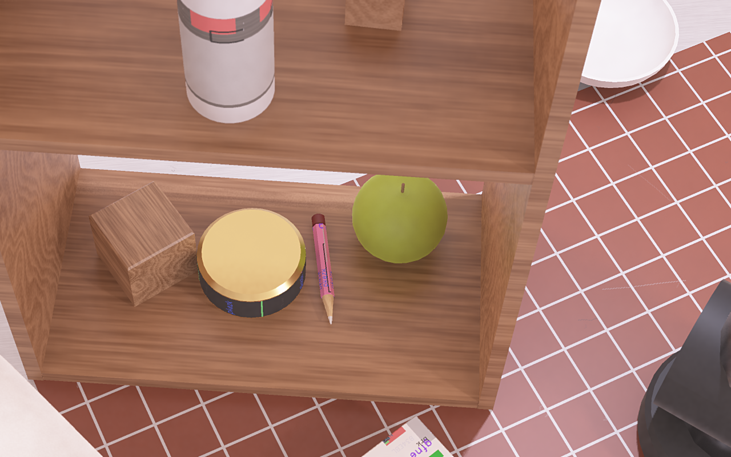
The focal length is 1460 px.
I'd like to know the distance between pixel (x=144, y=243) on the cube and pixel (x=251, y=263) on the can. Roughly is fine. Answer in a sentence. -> The segment joining pixel (x=144, y=243) on the cube and pixel (x=251, y=263) on the can has a length of 0.08 meters.
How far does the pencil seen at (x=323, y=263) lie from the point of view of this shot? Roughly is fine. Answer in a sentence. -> The z-distance from the camera to the pencil seen at (x=323, y=263) is 1.16 meters.
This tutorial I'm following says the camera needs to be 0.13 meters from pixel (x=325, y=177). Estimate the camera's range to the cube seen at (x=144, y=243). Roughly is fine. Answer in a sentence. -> In camera coordinates, the cube seen at (x=144, y=243) has a depth of 1.11 meters.
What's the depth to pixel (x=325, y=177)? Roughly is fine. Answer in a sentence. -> Along the camera's viewing axis, pixel (x=325, y=177) is 1.23 meters out.
